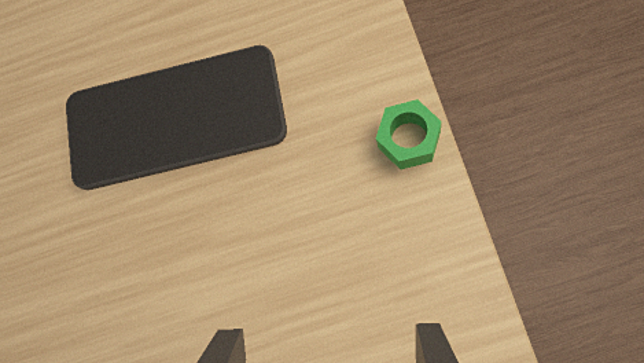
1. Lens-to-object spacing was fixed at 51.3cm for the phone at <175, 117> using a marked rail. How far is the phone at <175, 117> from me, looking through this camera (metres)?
0.513 m
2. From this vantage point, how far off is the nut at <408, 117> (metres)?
around 0.468 m
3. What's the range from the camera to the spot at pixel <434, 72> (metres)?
around 1.717 m
